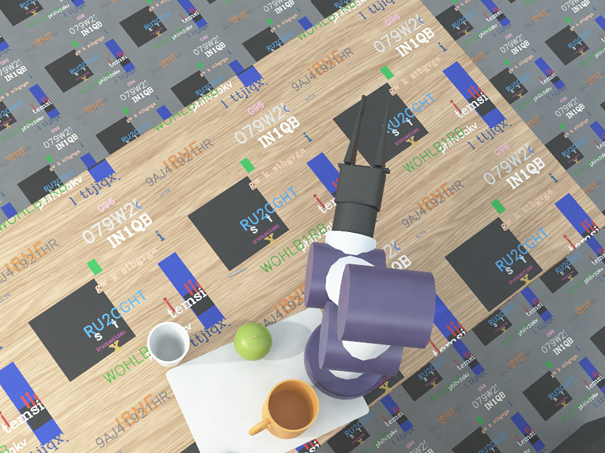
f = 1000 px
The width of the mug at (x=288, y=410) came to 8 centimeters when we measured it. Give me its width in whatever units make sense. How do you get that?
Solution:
Physical size = 8.0 cm (given)
There's nothing to calculate: the width is 8.0 cm.
